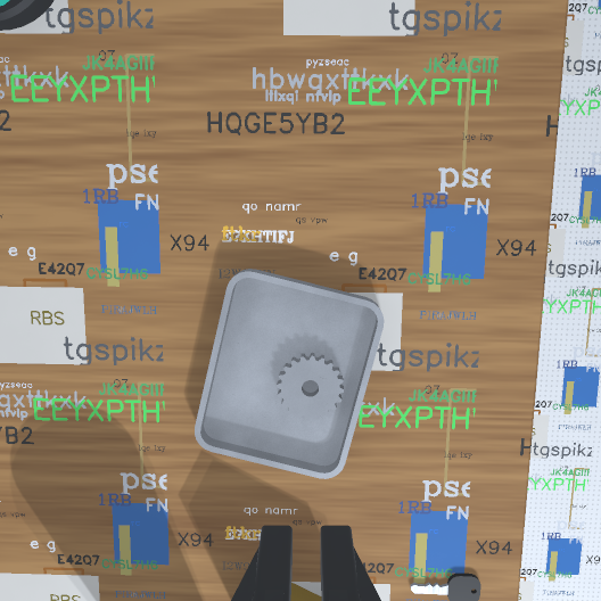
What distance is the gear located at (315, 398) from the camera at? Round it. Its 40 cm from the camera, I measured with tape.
40 cm

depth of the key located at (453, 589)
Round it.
around 43 cm

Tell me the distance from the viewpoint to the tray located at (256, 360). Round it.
around 41 cm

